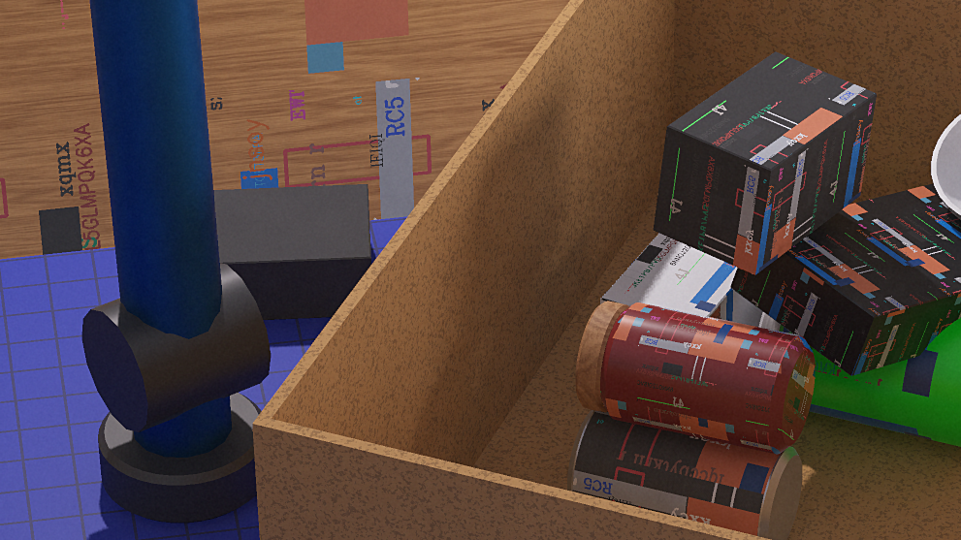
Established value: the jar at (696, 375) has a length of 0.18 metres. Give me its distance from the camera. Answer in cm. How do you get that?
Actual span ~ 18.0 cm (as stated)
Endpoints: (579, 351), (811, 399)
Span in the image = sqrt((811 - 579)**2 + (399 - 351)**2) = 237 px
Focal length ~ 4470 px
Distance = focal length * actual span / span in the image = 4470 * 18.0 / 237 = 339.5 cm
